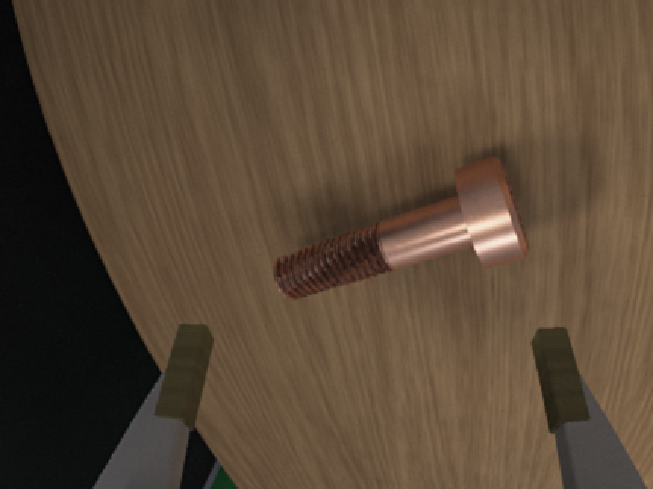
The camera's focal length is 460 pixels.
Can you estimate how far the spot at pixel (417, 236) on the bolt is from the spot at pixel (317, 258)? about 4.2 centimetres
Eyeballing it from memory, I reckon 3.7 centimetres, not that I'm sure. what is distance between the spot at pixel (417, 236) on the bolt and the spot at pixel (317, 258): about 4.2 centimetres
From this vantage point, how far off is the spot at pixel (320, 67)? about 16.4 centimetres
